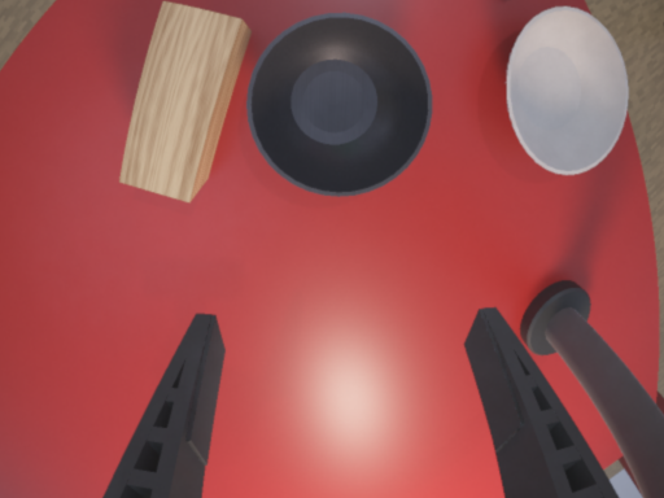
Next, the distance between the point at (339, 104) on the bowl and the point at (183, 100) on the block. They're about 4.5 inches apart.
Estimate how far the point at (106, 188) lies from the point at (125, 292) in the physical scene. 3.9 inches
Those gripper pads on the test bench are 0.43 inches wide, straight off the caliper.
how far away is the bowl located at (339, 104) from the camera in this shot Roughly 10.5 inches from the viewpoint.
